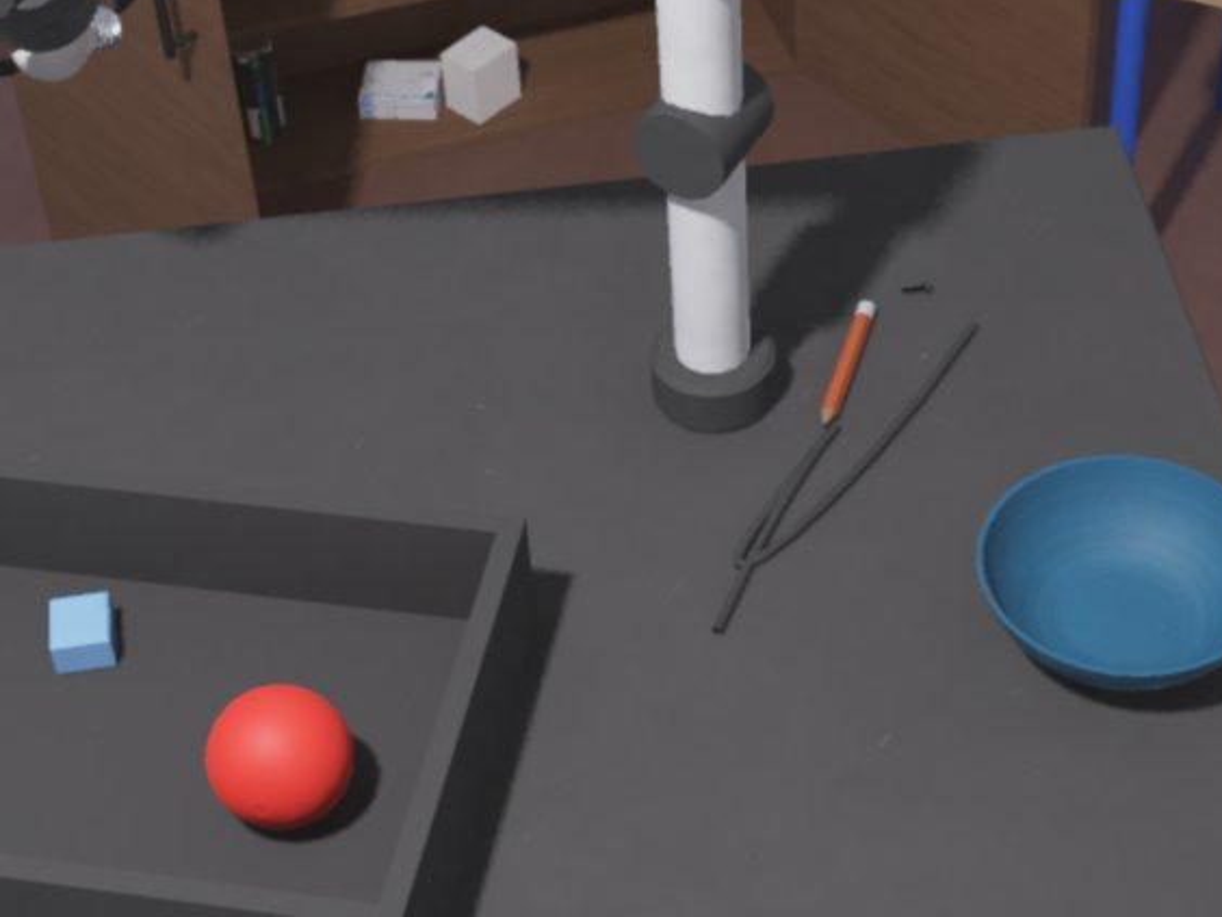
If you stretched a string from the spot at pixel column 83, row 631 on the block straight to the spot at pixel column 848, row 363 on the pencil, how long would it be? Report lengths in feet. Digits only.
1.5

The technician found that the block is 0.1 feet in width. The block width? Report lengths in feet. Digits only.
0.1

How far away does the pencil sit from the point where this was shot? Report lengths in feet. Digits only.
5

